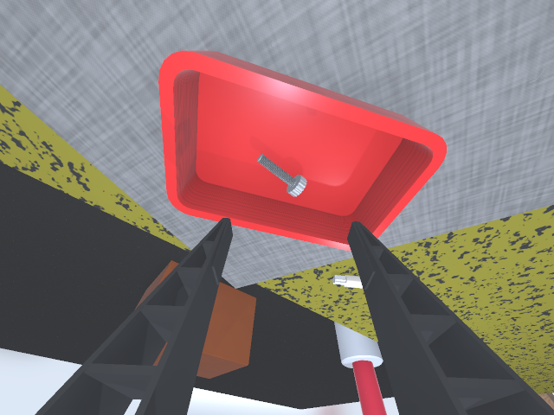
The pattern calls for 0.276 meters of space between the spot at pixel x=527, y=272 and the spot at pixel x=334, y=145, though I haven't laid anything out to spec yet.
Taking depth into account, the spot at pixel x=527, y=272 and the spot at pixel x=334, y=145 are 0.328 meters apart.
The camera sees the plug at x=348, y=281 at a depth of 0.272 meters.
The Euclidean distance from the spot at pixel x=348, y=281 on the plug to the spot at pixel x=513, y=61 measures 0.247 meters.
